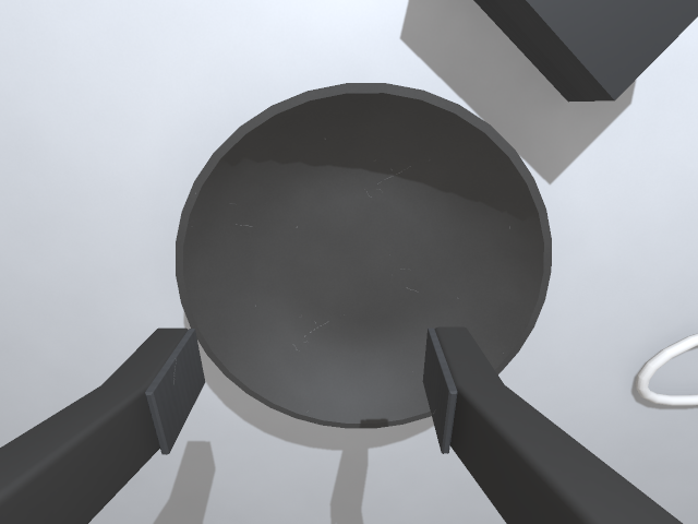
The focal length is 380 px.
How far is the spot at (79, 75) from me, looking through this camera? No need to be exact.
Around 15 centimetres.
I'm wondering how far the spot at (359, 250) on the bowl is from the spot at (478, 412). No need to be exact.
My estimate is 11 centimetres.
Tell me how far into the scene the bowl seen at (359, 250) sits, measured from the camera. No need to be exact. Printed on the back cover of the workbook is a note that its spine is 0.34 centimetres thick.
Depth: 17 centimetres.
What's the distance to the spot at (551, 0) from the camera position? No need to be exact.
It's about 12 centimetres away.
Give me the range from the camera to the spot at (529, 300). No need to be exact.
The camera is 16 centimetres from the spot at (529, 300).
